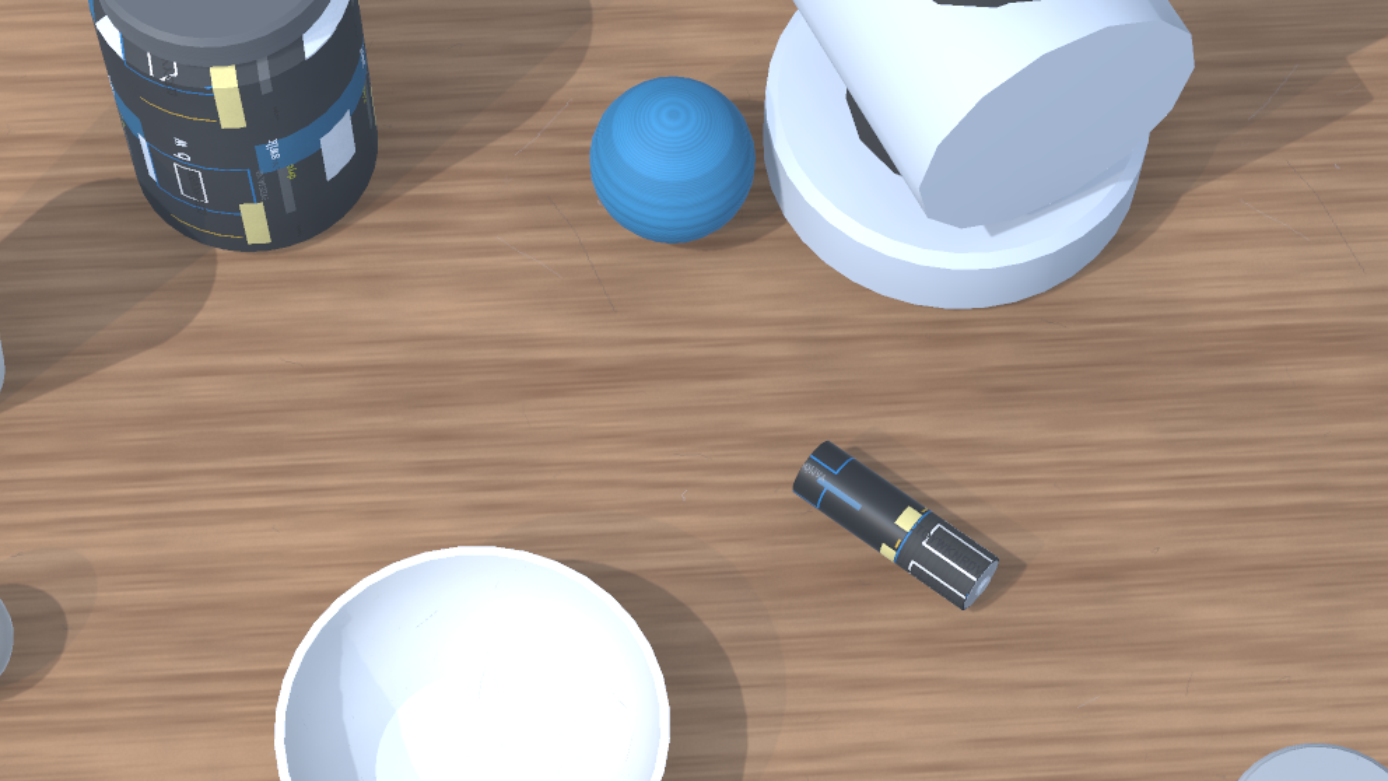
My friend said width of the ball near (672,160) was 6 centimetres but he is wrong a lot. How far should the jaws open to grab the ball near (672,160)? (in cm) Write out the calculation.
Depth ≈ 105.7 cm
Opposite edges: (598, 196), (745, 123)
Span in the image = sqrt((745 - 598)^2 + (196 - 123)^2) = 164 px
Focal length ≈ 3130 px
Actual span = depth * span in the image / focal length = 105.7 * 164 / 3130 = 5.5 cm
